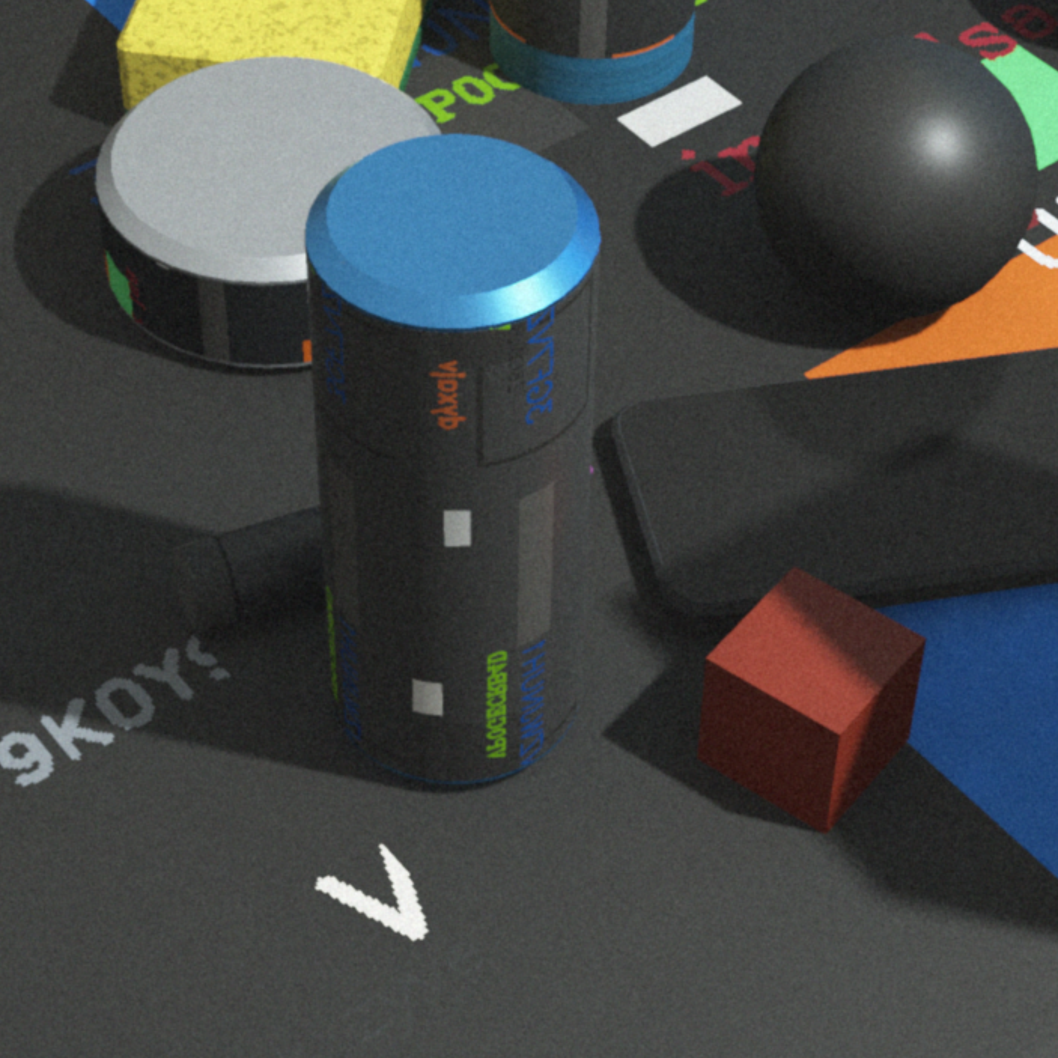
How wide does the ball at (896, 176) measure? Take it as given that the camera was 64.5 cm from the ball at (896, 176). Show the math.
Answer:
Distance from the camera: about 64.5 cm, as given
Edges: (754, 177), (1037, 177)
Apparent span = 1037 - 754 = 283 px
Focal length: about 2760 px
Physical span = distance from the camera * apparent span / focal length = 64.5 * 283 / 2760 = 6.6 cm
